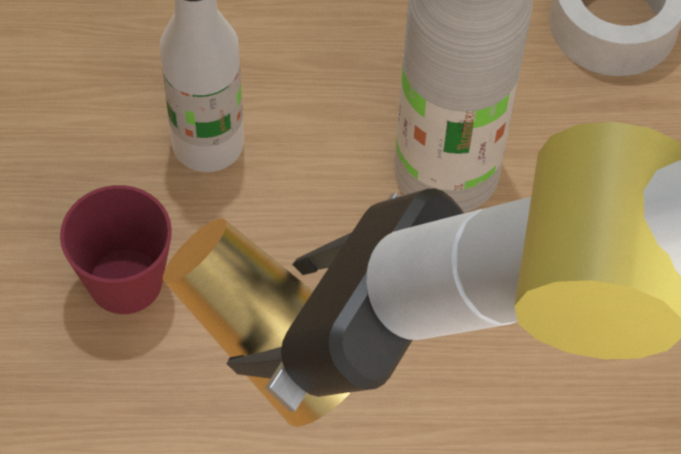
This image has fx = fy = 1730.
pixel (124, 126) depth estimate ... 1439 millimeters
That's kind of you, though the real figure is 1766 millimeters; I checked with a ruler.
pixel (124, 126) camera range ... 1766 millimeters
